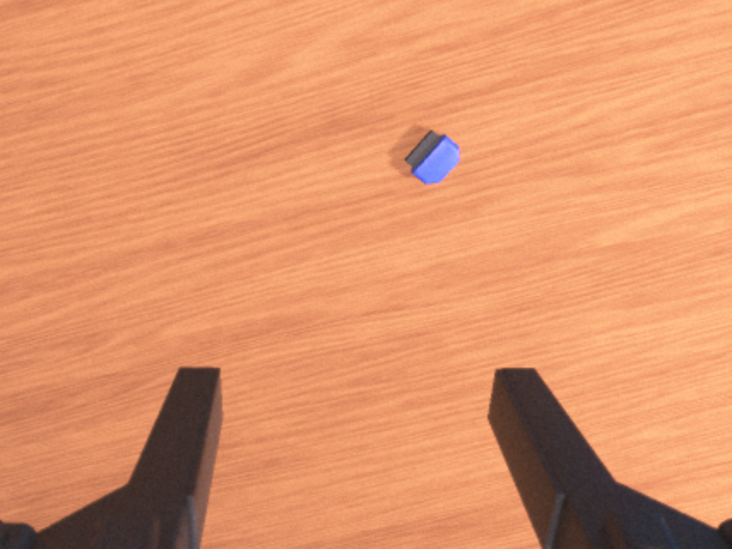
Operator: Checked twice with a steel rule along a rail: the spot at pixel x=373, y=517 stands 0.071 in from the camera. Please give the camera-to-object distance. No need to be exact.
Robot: It looks closer to 20 in, so I'd double-check that 0.071 in.
